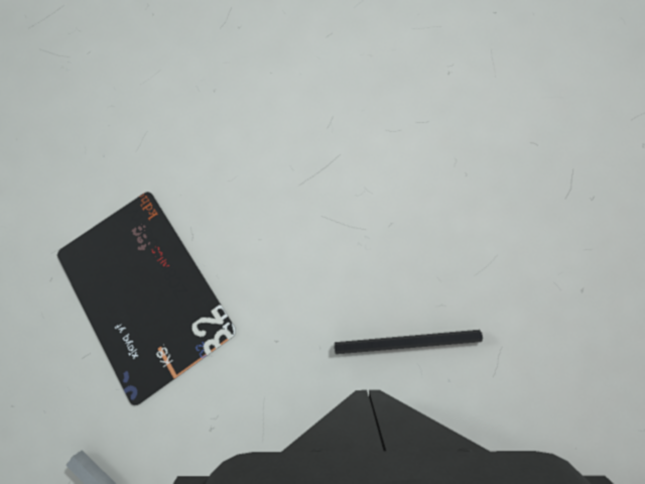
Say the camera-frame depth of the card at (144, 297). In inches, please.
7.4 in

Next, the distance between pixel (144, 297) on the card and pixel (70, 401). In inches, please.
2.1 in

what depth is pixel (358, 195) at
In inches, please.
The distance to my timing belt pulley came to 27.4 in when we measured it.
7.5 in

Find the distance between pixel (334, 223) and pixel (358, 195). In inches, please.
0.7 in

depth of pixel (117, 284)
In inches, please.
7.5 in

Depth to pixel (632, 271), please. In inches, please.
6.6 in

